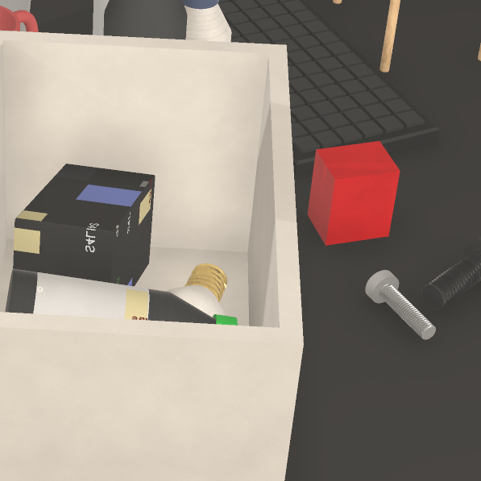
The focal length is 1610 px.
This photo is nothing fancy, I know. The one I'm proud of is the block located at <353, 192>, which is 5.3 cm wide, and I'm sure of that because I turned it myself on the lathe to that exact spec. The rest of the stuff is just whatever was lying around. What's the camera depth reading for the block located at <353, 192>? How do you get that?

Physical size ≈ 5.3 cm (as stated)
Endpoints: (310, 198), (397, 187)
Size in pixels = √((397 - 310)² + (198 - 187)²) = 88 px
Depth = focal length × physical size / size in pixels = 1610 × 5.3 / 88 = 97.0 cm
